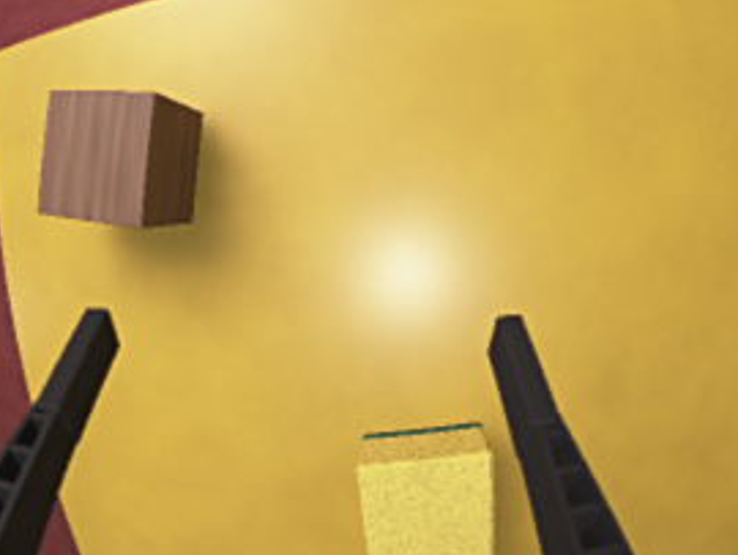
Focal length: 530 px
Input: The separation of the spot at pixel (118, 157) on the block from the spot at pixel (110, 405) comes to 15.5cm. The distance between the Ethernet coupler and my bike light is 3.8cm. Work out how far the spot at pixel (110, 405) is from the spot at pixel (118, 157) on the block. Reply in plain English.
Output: I get 15.5cm.
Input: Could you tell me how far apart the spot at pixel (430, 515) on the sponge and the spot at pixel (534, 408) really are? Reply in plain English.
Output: Straight line: 14.4cm.
